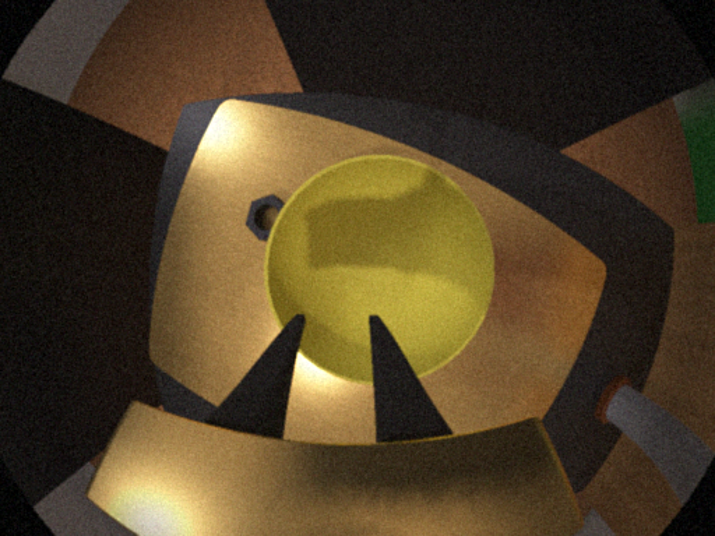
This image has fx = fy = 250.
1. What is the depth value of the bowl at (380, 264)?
230 mm, roughly.
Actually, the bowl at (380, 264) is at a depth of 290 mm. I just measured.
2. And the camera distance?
290 mm.
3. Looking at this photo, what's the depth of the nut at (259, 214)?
That's 282 mm.
